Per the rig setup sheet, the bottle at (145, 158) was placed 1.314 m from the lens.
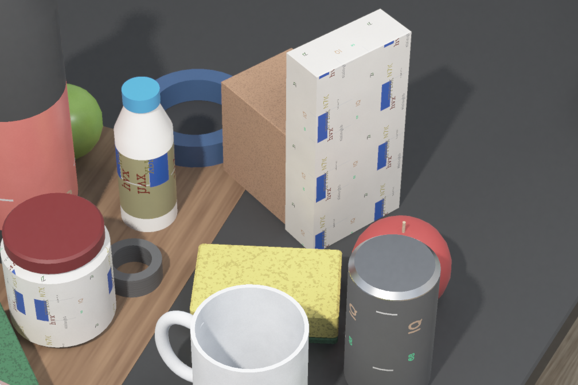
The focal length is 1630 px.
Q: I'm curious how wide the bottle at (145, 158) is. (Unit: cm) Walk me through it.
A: Depth ≈ 131.4 cm (your figure)
Edge pixels: (115, 156), (174, 152)
Apparent span = √((174 - 115)² + (156 - 152)²) = 59 px
Actual span = depth × apparent span / focal length = 131.4 × 59 / 1630 = 4.8 cm
